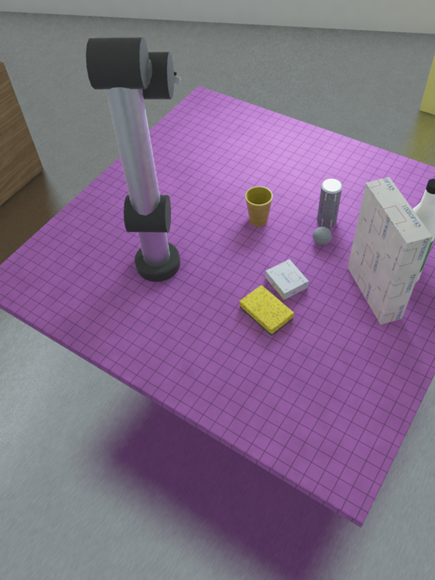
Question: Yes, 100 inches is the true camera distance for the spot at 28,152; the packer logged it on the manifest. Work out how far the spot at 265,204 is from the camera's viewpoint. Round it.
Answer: 58 inches

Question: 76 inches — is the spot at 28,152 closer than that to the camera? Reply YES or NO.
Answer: NO

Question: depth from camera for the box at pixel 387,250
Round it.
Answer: 47 inches

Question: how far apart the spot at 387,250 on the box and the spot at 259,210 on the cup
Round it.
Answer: 16 inches

